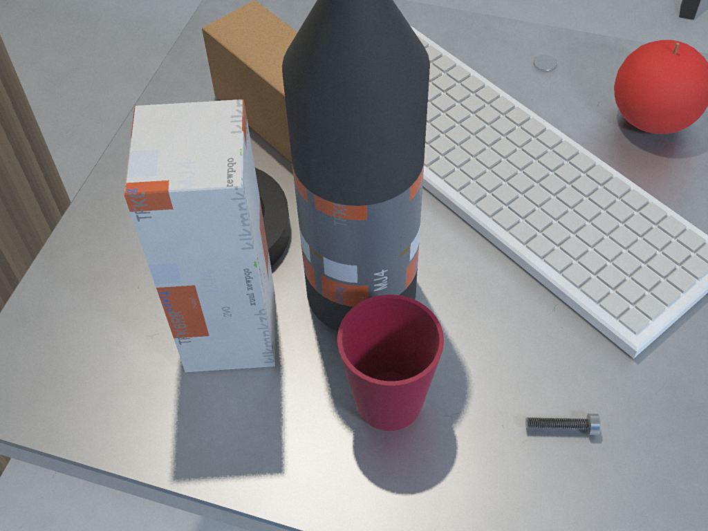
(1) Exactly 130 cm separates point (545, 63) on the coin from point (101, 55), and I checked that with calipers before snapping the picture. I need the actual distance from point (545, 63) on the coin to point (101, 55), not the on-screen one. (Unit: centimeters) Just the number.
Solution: 130
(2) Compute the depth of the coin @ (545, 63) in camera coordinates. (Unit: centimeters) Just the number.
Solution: 78.1
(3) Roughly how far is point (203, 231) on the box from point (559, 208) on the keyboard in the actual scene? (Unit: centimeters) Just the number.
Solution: 29.6
